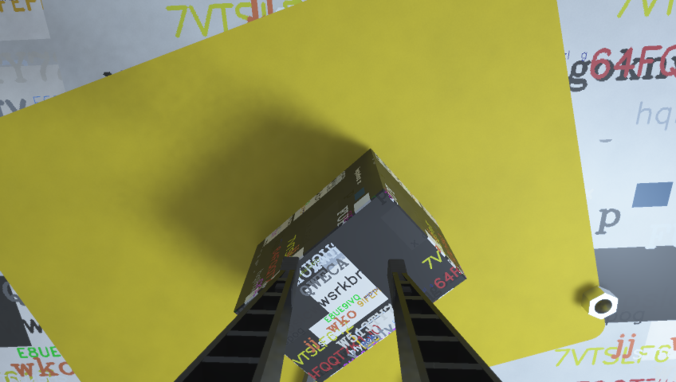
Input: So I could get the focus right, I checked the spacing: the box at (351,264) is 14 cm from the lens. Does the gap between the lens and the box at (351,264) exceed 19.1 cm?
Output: no
